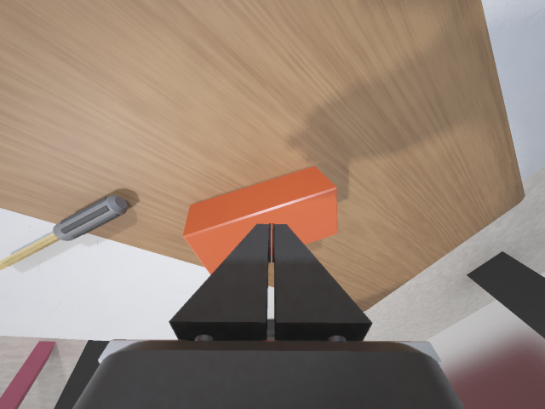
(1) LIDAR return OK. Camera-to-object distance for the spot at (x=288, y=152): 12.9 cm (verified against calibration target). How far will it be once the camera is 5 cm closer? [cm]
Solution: 7.9
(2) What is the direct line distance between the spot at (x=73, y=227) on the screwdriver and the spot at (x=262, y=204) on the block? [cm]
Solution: 11
